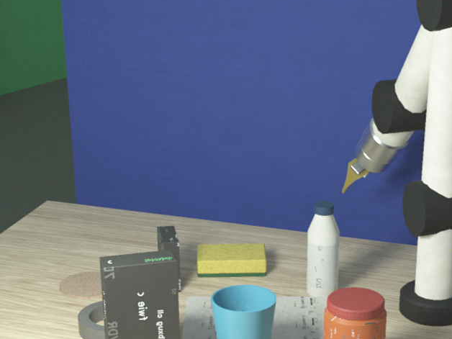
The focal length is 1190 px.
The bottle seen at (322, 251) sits 1.81 m from the camera.
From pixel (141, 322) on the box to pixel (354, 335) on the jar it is 0.28 m.
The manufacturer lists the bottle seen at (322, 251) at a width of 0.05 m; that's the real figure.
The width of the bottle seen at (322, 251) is 0.05 m.
